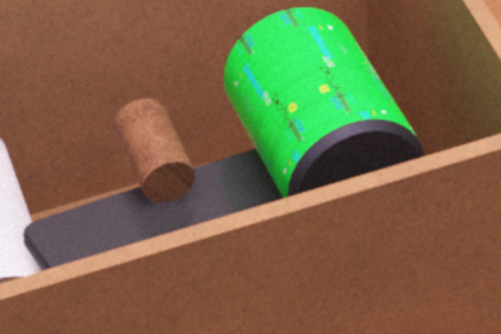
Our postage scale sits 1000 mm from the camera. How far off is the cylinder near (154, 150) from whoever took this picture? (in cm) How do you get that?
True size ≈ 2.7 cm
Opposite edges: (130, 161), (177, 139)
Size in pixels = √((177 − 130)² + (161 − 139)²) = 52 px
Focal length ≈ 2160 px
Distance = focal length × true size / size in pixels = 2160 × 2.7 / 52 = 112.2 cm
